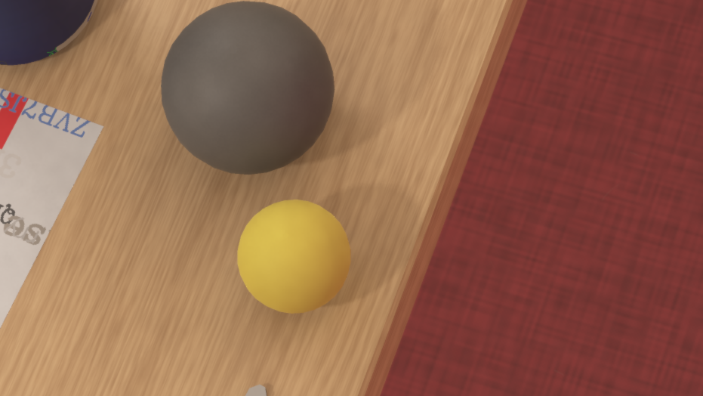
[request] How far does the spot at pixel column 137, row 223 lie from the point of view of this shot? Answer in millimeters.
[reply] 897mm
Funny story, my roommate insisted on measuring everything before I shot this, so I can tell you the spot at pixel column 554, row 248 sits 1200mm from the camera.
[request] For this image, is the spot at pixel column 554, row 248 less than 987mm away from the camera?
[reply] no
